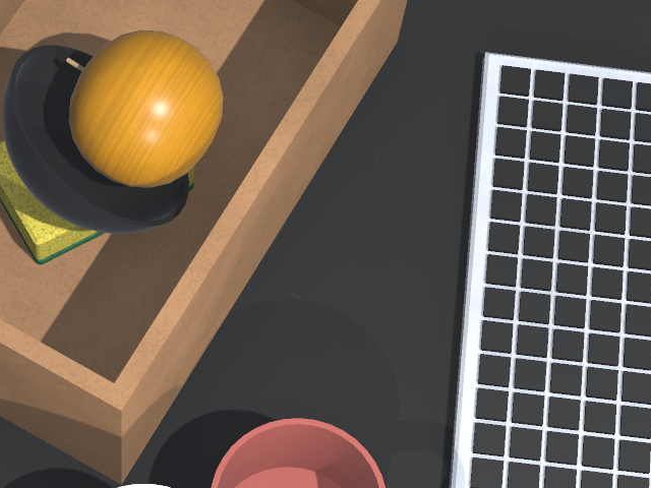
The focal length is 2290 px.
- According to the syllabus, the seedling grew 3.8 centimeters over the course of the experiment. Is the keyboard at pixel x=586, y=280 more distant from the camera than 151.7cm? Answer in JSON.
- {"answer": false}
